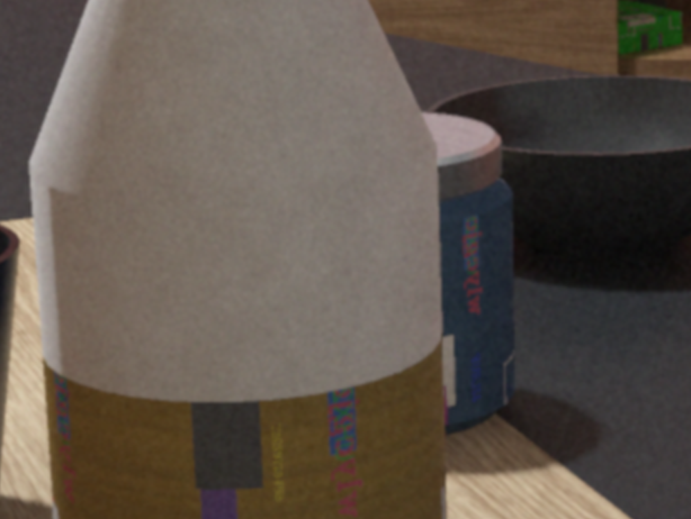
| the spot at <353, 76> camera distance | 49 cm |
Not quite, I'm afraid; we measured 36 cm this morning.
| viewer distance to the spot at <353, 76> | 36 cm |
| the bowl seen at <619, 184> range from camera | 79 cm |
